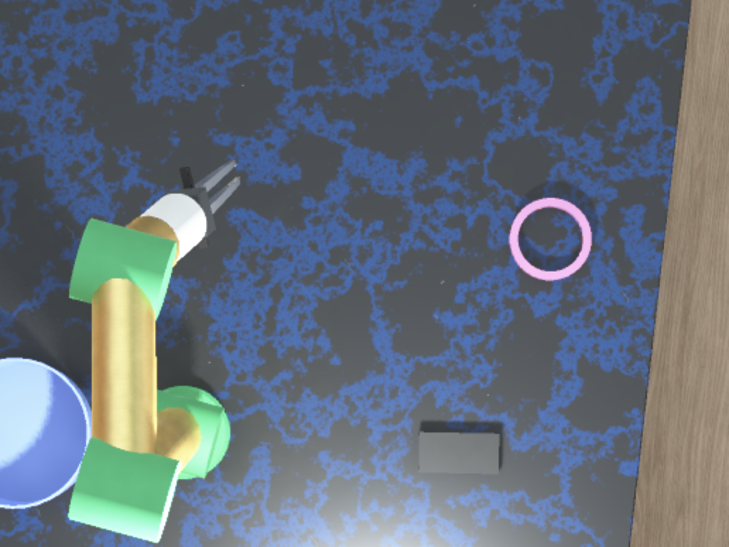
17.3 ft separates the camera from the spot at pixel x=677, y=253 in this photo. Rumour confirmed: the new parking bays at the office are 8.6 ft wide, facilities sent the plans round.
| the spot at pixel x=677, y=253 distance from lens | 17.3 ft. |
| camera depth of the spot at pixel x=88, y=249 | 12.8 ft. |
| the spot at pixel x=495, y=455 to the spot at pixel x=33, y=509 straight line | 1.9 ft. |
